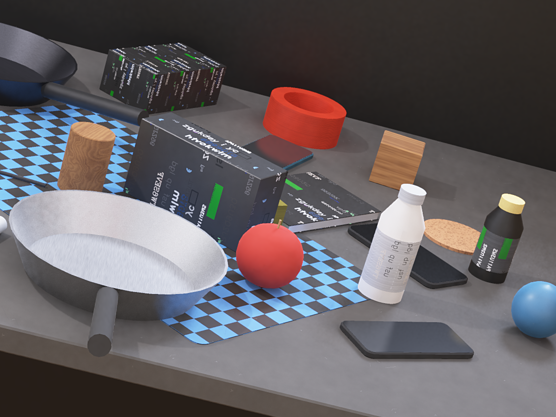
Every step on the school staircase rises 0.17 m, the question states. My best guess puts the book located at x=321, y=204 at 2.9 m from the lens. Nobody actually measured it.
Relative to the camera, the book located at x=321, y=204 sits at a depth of 2.08 m.
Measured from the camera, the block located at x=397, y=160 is 2.23 m away.
